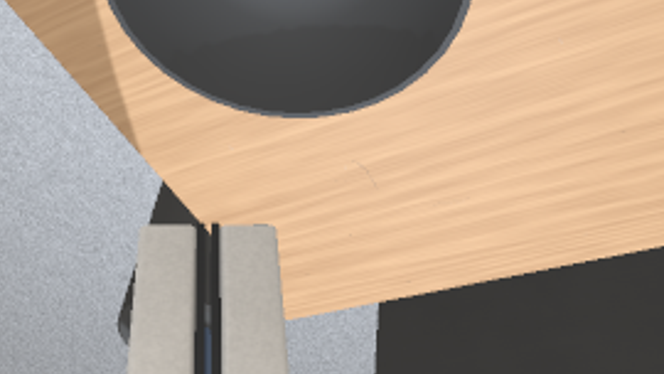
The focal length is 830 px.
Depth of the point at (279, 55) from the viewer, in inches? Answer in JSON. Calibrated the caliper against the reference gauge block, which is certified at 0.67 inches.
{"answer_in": 14}
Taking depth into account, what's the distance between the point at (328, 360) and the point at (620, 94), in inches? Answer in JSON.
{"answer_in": 62}
